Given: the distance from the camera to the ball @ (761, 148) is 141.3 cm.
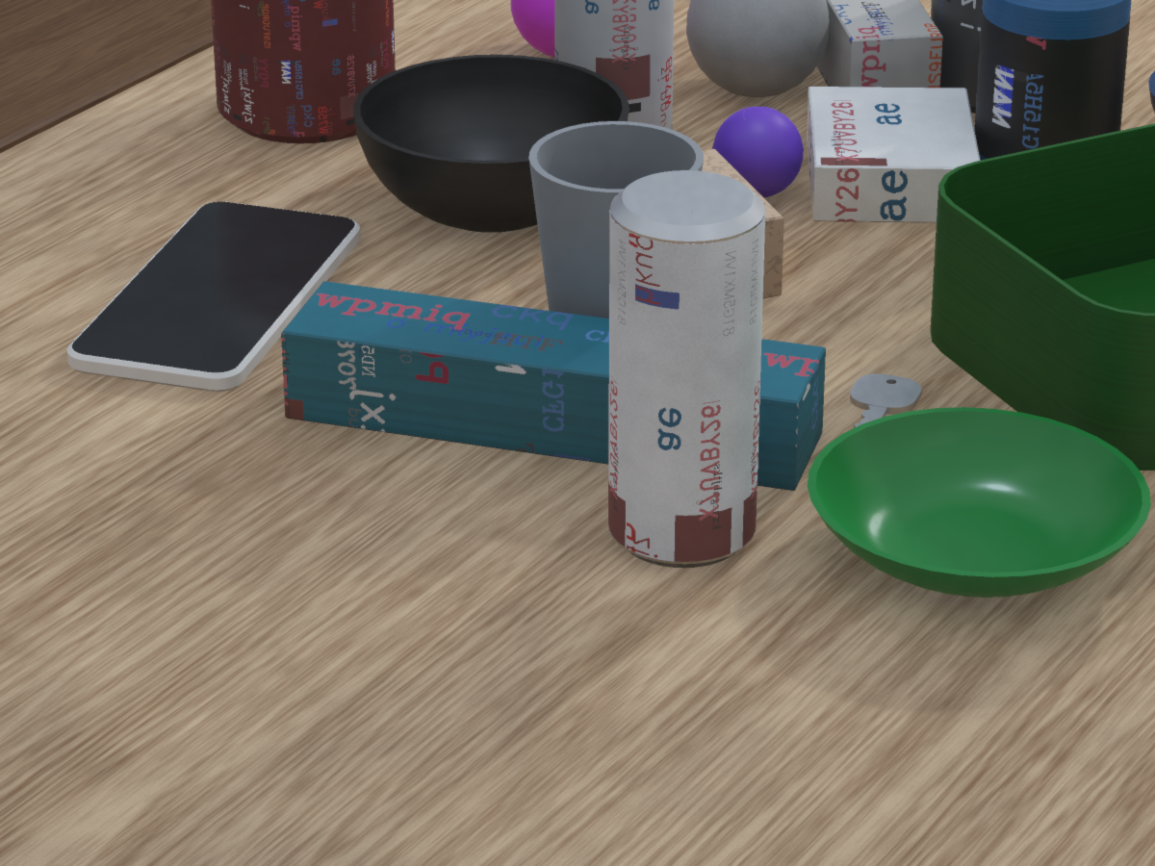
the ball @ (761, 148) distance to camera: 141.3 cm
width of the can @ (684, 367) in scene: 5.2 cm
